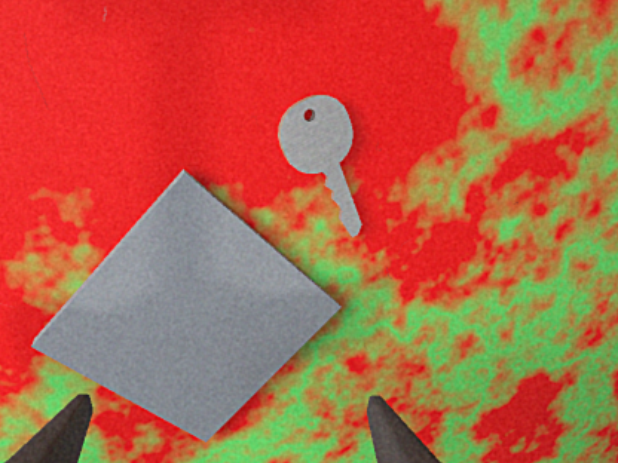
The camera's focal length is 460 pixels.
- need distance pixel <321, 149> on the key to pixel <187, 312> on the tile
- I'd say 7.5 cm.
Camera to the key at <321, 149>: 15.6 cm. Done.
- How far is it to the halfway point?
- That would be 7.8 cm.
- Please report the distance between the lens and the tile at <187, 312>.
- The camera is 15.8 cm from the tile at <187, 312>.
